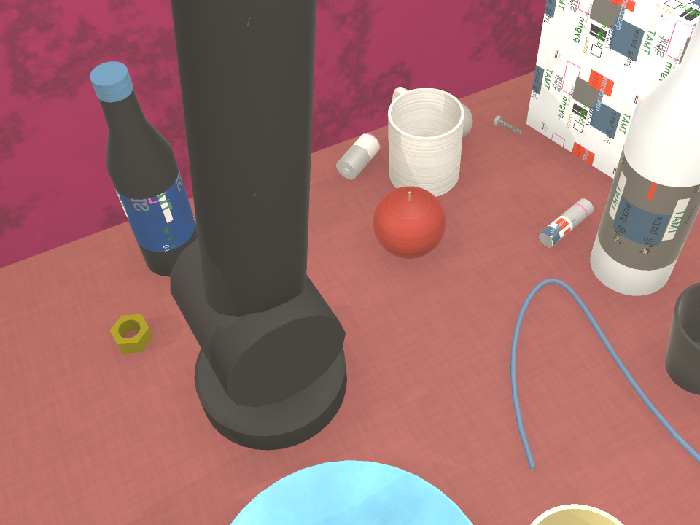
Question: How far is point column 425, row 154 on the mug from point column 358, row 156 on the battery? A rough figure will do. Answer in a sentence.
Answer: As the crow flies, point column 425, row 154 on the mug to point column 358, row 156 on the battery is 4 inches.

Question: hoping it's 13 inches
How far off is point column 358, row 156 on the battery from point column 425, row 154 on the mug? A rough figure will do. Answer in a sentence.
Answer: The vector from point column 425, row 154 on the mug to point column 358, row 156 on the battery has a length of 4 inches.

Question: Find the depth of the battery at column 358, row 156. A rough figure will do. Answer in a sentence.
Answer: The battery at column 358, row 156 has a depth from the camera of 34 inches.

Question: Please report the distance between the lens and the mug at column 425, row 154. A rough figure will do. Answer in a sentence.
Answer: The mug at column 425, row 154 has a depth from the camera of 31 inches.

